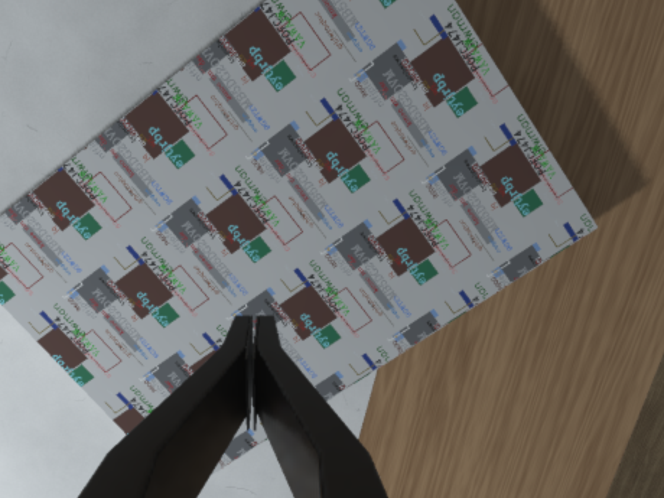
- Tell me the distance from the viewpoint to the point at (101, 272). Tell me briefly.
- 248 mm from the camera.
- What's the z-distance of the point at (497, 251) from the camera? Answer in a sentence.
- I'd say 258 mm.
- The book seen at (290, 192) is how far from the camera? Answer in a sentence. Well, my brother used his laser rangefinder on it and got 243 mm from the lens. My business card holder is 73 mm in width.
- I'll go with the given 243 mm.
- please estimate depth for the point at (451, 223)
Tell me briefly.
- Depth: 252 mm.
